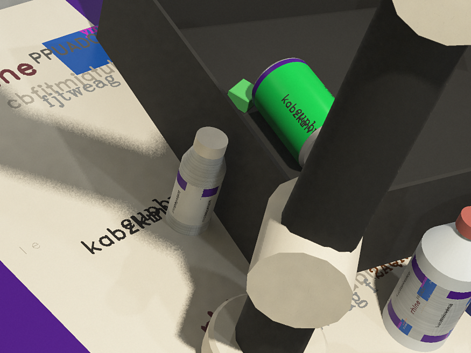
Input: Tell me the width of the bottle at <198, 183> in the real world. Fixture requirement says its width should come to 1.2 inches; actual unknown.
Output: 1.6 inches.
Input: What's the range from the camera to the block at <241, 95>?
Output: 45 inches.
